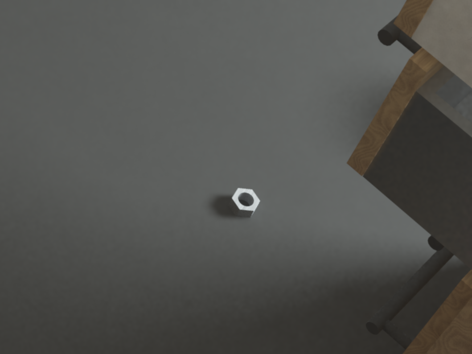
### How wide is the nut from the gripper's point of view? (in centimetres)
1.9

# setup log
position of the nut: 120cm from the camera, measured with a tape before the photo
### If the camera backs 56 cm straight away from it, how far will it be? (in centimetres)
176

